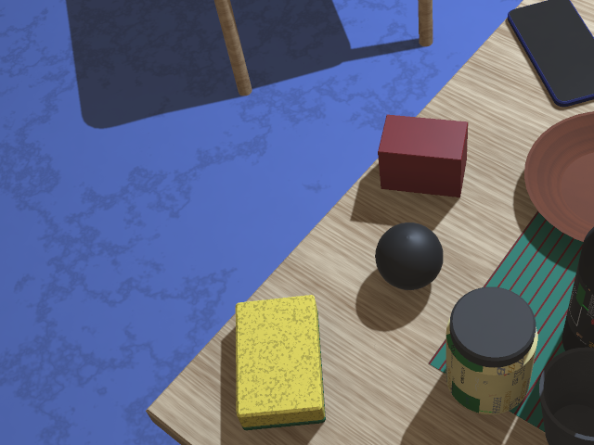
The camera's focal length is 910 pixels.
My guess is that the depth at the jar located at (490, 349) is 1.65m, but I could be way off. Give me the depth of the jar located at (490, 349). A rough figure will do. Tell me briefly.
The distance between the lens and the jar located at (490, 349) is 0.67m.

